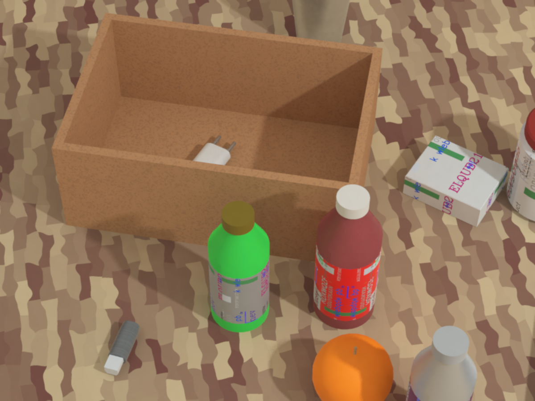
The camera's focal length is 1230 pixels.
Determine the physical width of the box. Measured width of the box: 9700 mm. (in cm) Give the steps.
9700 mm can't be right, so I'll go by the picture.
Distance ≈ 130.1 cm
Endpoints: (415, 161), (495, 198)
Apparent size = √((495 - 415)² + (198 - 161)²) = 88 px
True size = distance · apparent size / focal length = 130.1 · 88 / 1230 = 9.3 cm
